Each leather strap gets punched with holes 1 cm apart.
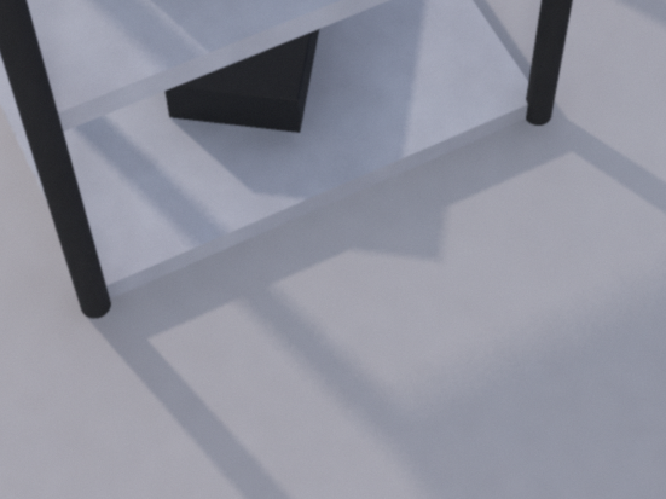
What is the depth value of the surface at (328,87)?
Approximately 79 cm.

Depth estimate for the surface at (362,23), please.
Approximately 80 cm.

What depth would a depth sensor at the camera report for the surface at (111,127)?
Approximately 78 cm.

